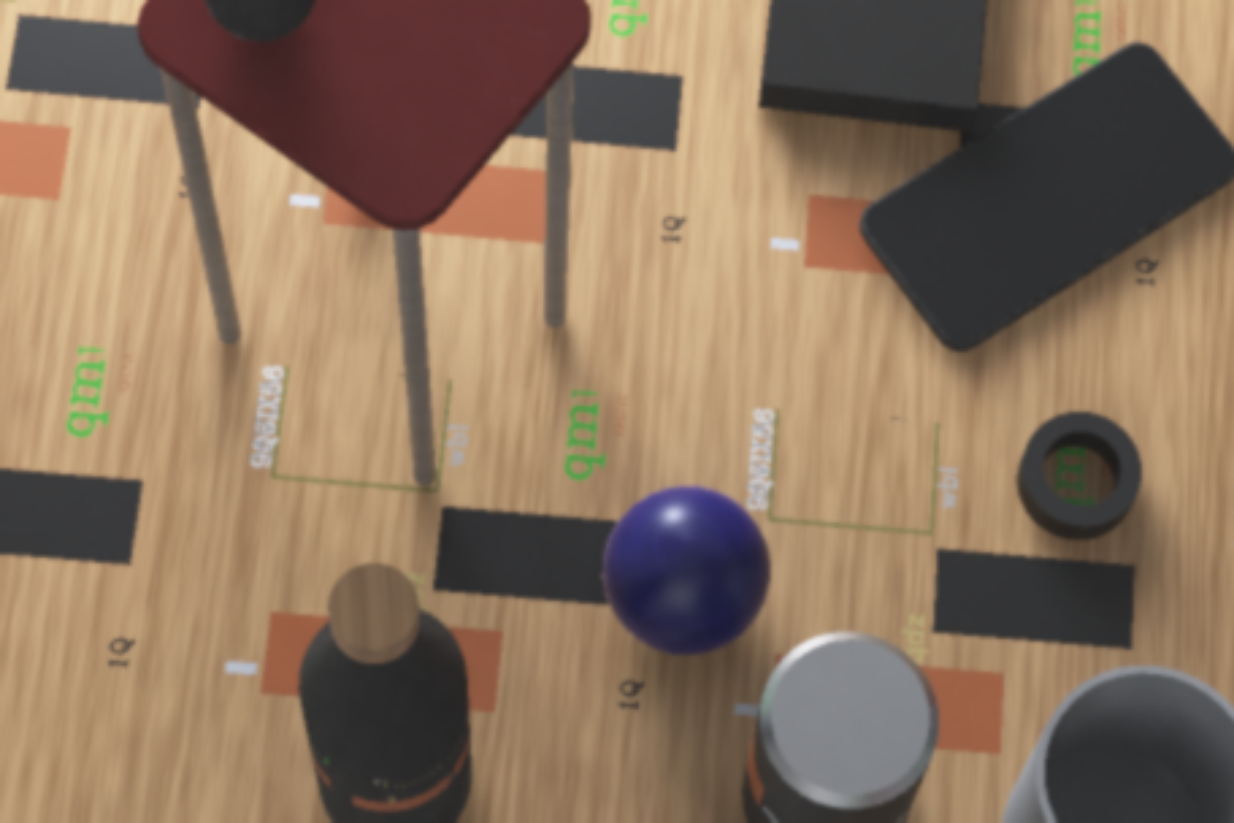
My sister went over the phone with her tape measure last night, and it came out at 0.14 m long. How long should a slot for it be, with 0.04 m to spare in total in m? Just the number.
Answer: 0.18
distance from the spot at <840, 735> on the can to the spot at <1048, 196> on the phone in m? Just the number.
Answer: 0.27
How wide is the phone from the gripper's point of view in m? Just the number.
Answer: 0.07
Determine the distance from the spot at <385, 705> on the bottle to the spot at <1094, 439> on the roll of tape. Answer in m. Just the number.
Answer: 0.32
